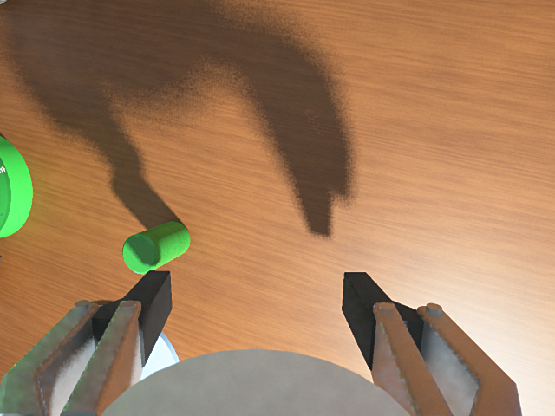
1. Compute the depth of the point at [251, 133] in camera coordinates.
18.5cm
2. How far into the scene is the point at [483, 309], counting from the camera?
17.4cm
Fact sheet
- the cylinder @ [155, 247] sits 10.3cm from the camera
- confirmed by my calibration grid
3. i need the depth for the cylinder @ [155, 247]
10.3cm
